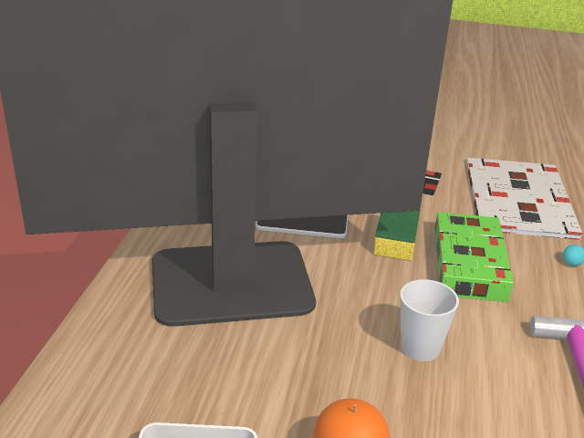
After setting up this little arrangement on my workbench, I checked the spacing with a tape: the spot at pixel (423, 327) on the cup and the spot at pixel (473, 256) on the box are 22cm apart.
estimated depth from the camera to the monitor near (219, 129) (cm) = 91
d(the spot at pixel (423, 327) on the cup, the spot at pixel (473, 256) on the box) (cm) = 22
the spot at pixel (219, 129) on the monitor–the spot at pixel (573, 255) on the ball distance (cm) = 58
